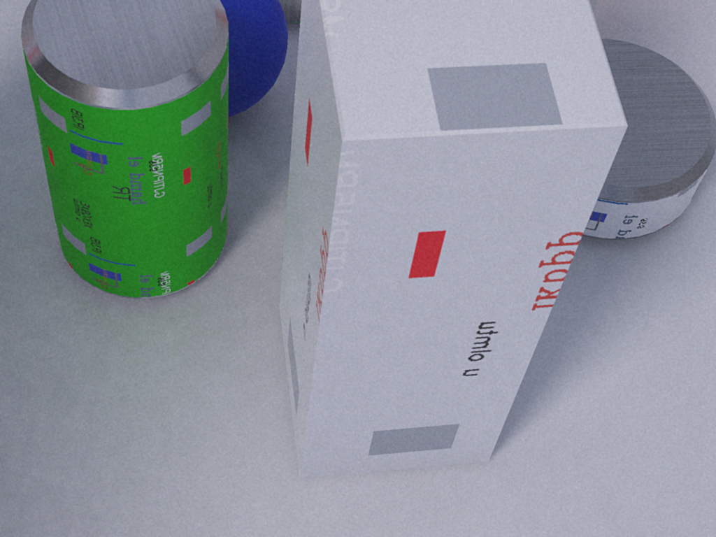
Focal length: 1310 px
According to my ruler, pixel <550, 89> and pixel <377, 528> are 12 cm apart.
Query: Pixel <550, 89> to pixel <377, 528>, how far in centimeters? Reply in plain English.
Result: The 3D distance between pixel <550, 89> and pixel <377, 528> comes to 12 cm.
